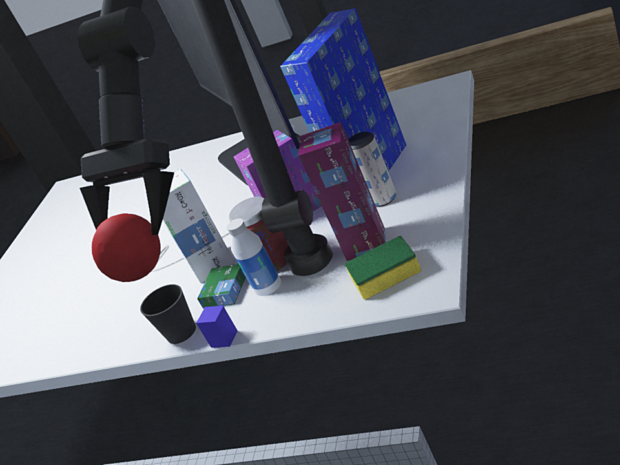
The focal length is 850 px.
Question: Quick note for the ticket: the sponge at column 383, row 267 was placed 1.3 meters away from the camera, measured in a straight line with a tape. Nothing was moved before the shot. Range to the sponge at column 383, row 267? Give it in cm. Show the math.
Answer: Distance from the camera ≈ 130.0 cm (your figure)
No estimate is needed, so the answer is 130.0 cm.
